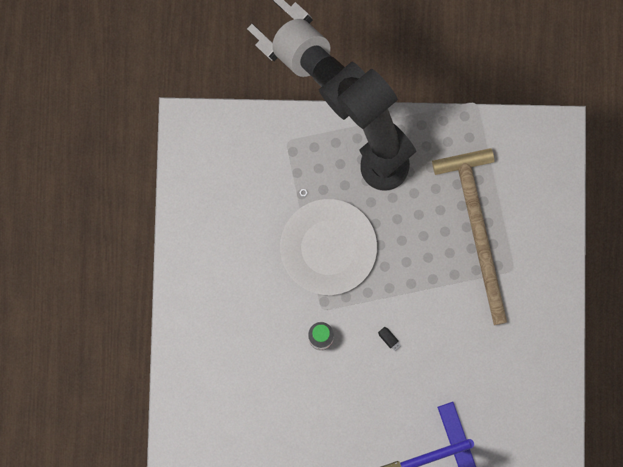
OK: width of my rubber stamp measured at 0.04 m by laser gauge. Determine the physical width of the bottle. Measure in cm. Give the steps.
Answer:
Depth ≈ 340.1 cm
Opposite edges: (308, 336), (333, 336)
Size in pixels = 333 - 308 = 25 px
Focal length ≈ 1930 px
True size = depth · size in pixels / focal length = 340.1 · 25 / 1930 = 4.4 cm
